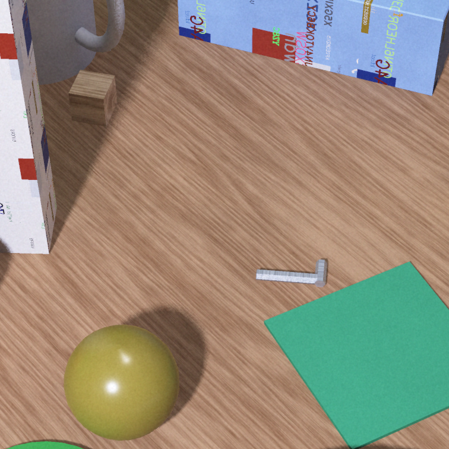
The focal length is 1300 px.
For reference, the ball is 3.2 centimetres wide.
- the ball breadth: 3.2 centimetres
